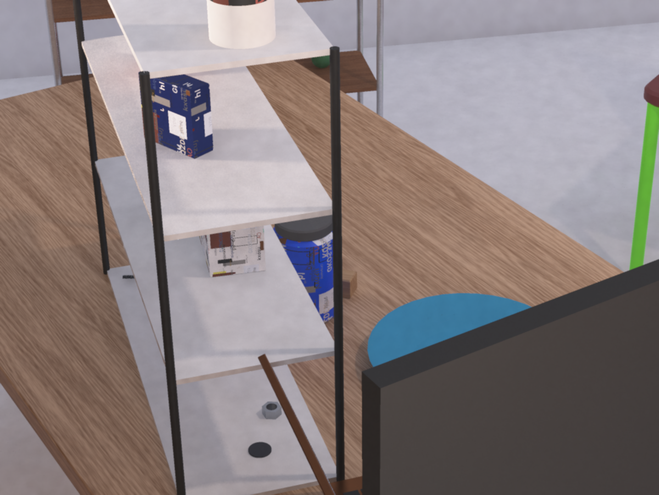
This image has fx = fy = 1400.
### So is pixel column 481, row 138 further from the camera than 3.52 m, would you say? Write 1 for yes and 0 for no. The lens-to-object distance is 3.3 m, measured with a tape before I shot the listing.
0

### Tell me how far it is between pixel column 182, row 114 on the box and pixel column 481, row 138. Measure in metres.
The Euclidean distance from pixel column 182, row 114 on the box to pixel column 481, row 138 measures 2.09 m.

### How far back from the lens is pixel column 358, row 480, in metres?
The distance from the camera to pixel column 358, row 480 is 1.34 m.

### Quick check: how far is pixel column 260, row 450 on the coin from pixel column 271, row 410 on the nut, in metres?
The 3D distance between pixel column 260, row 450 on the coin and pixel column 271, row 410 on the nut comes to 0.06 m.

